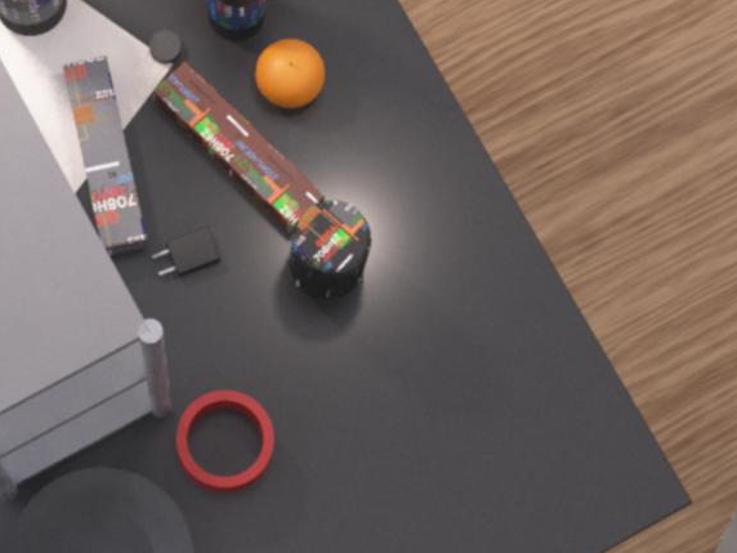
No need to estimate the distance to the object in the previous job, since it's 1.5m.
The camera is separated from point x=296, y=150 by 2.53m.
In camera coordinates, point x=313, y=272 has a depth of 2.39m.
